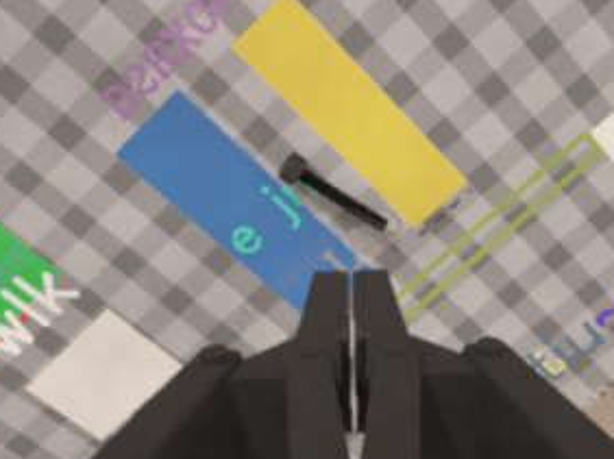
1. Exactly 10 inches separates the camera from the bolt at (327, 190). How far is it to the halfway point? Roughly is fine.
5 inches
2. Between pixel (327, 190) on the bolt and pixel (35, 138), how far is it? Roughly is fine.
about 4 inches
